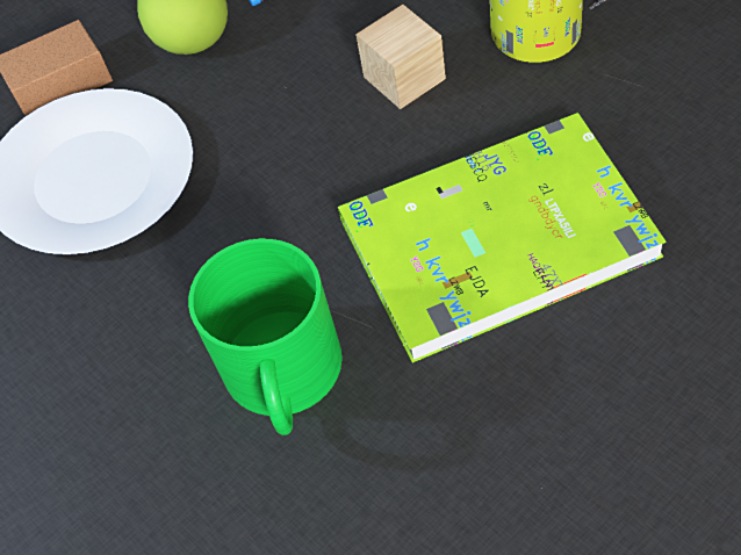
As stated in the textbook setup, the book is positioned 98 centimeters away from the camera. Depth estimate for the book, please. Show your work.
Distance ≈ 98.0 cm (your figure)
Answer: 98.0 cm
